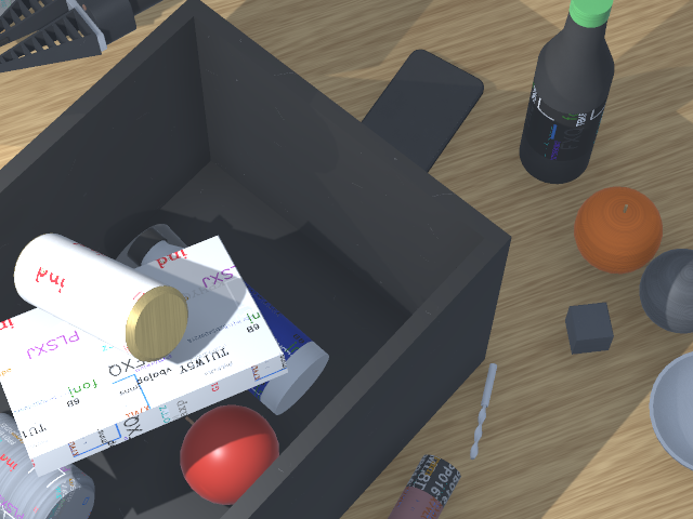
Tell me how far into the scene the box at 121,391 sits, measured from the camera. Approximately 1175 millimetres.
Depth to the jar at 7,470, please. Approximately 1236 millimetres.
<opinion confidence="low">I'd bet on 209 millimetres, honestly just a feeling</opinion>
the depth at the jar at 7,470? Approximately 1236 millimetres.
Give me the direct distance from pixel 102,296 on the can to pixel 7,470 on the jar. Approximately 174 millimetres.
